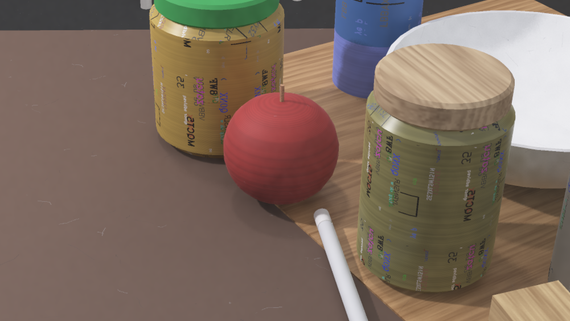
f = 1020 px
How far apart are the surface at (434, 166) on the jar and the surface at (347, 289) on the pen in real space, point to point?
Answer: In the real scene, the surface at (434, 166) on the jar and the surface at (347, 289) on the pen are separated by 83 mm, point to point.
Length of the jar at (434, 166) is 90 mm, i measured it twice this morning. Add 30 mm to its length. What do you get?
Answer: Going by the figure you gave, it's 120 mm.
